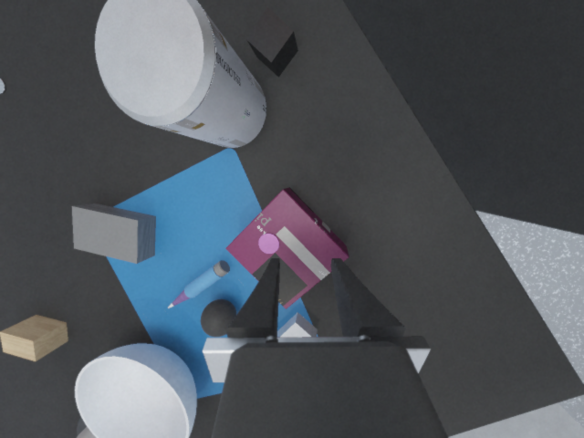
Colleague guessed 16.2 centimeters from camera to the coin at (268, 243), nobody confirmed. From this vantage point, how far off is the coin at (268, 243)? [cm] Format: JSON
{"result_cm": 20.6}
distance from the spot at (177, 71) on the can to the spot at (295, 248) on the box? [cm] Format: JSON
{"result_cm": 15.2}
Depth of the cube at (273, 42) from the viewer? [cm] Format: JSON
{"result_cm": 18.2}
